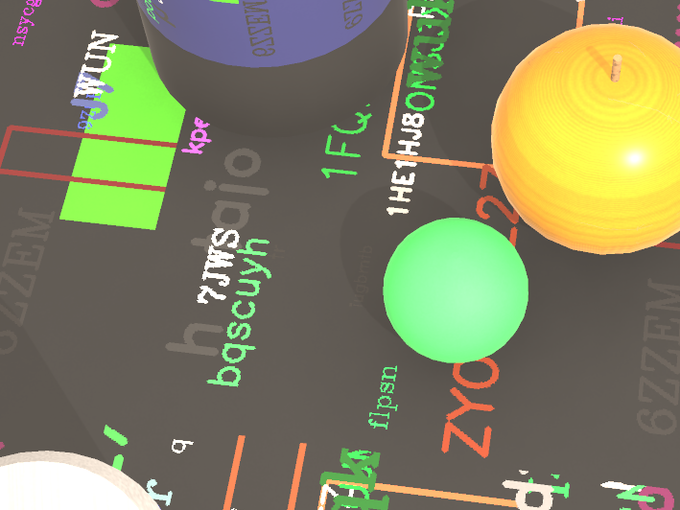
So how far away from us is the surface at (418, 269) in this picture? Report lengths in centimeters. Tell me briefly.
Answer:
Maybe 47.4 cm.
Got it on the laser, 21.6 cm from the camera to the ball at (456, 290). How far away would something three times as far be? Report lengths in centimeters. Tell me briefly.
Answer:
Going by the figure you gave, it's 64.8 cm.
